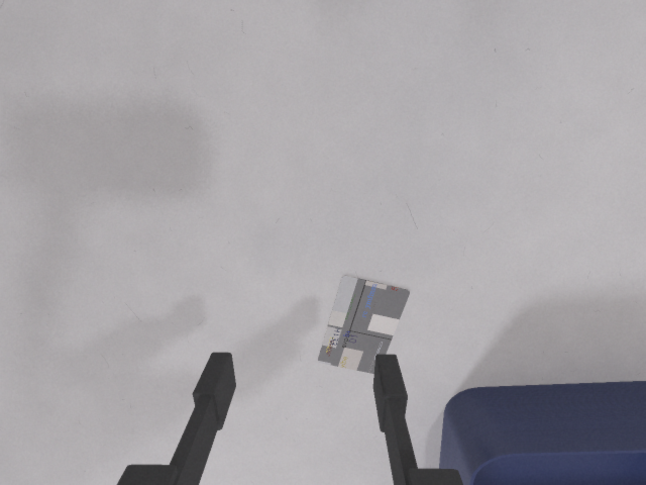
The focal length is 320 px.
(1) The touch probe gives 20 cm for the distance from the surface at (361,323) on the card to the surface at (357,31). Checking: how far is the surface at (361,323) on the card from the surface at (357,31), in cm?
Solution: That's given as 20 cm.
